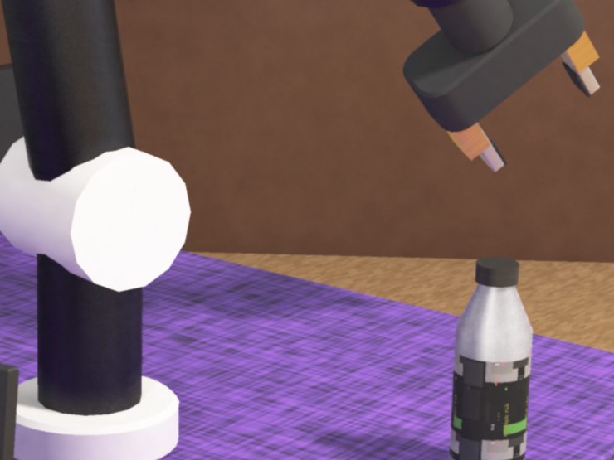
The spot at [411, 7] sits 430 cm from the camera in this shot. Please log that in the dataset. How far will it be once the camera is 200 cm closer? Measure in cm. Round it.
230
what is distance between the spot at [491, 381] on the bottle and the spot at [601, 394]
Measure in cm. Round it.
24
